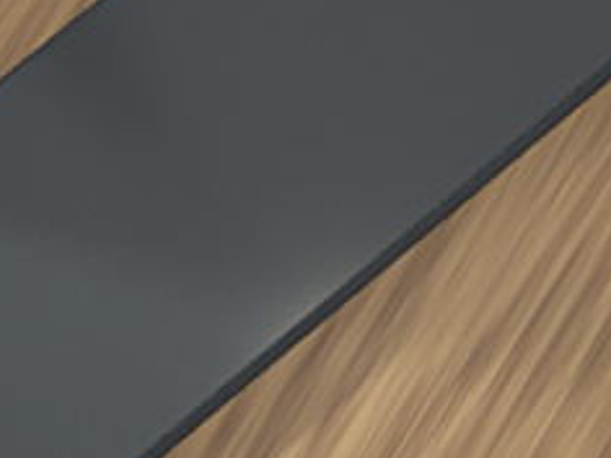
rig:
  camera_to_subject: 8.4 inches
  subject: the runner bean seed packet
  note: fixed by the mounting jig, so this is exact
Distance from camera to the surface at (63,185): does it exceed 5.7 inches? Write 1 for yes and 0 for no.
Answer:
1
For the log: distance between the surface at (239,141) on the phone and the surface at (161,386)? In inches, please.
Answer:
The vector from the surface at (239,141) on the phone to the surface at (161,386) has a length of 1.8 inches.
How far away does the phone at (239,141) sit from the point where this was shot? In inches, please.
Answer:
The camera is separated from the phone at (239,141) by 8 inches.
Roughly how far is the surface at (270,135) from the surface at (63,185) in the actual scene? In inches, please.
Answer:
The 3D distance between the surface at (270,135) and the surface at (63,185) comes to 1.6 inches.
